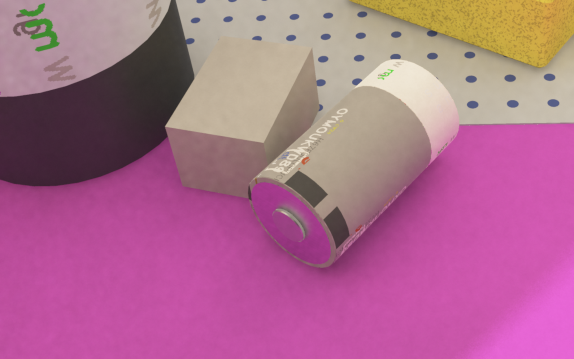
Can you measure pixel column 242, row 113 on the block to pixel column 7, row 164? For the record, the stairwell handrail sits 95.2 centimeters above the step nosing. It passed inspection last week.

8.3 centimeters.

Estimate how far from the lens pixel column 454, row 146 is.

29.3 centimeters.

